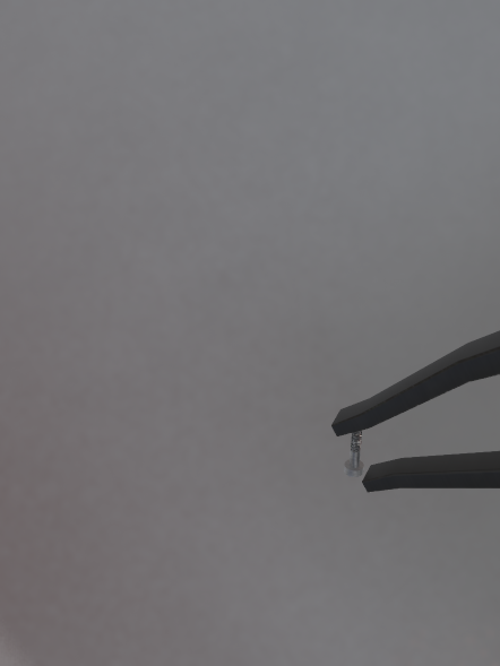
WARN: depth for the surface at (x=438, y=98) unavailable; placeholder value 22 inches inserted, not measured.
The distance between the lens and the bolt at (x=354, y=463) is 39 inches.
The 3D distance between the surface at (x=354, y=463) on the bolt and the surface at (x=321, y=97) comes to 44 inches.
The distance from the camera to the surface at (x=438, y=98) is 81 inches.
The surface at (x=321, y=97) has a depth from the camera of 81 inches.
